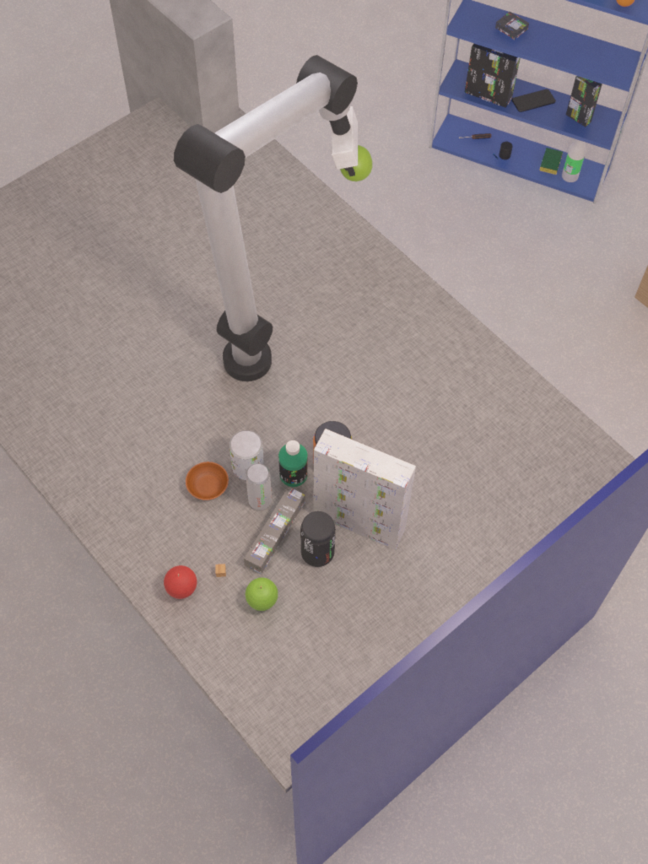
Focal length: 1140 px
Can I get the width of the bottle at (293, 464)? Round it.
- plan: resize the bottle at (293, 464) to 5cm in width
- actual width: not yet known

about 6cm

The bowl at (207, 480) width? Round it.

about 10cm

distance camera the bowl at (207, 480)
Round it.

about 260cm

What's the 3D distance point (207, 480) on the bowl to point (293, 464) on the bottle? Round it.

about 22cm

